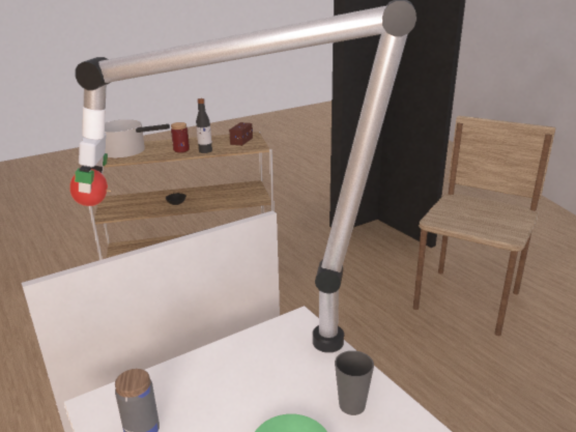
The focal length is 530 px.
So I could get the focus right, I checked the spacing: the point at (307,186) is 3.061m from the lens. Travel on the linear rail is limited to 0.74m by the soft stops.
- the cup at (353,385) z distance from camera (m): 0.771
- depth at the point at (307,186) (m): 3.061
